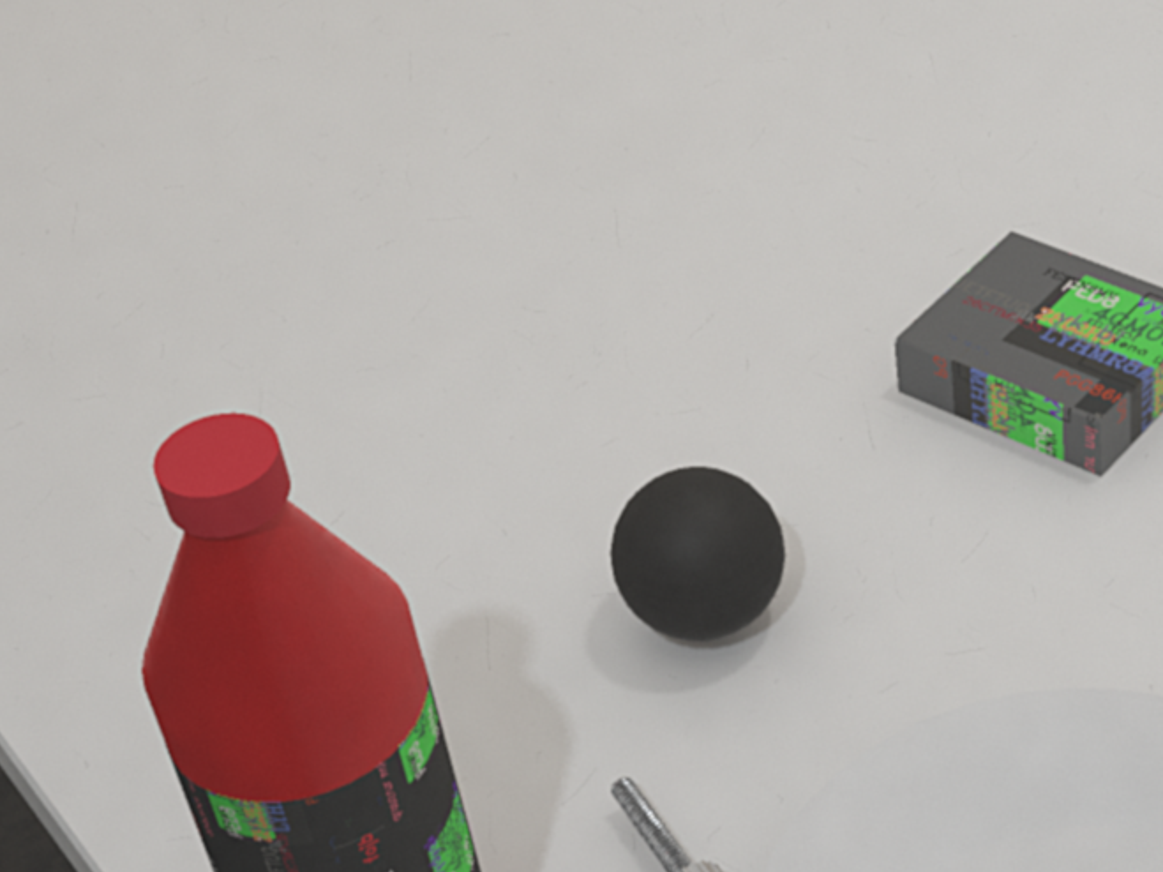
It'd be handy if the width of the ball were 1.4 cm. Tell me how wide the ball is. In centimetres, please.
Approximately 5.5 cm.
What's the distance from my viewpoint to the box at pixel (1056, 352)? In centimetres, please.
Approximately 90.4 cm.
